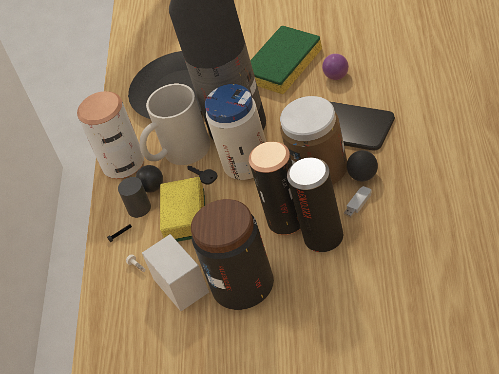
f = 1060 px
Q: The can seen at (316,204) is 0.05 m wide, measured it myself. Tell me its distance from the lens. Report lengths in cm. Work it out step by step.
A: Real span = 5.0 cm, as given
Edge pixels: (295, 210), (335, 200)
Apparent span = √((335 − 295)² + (210 − 200)²) = 41 px
Depth = focal length × real span / apparent span = 1060 × 5.0 / 41 = 129.3 cm
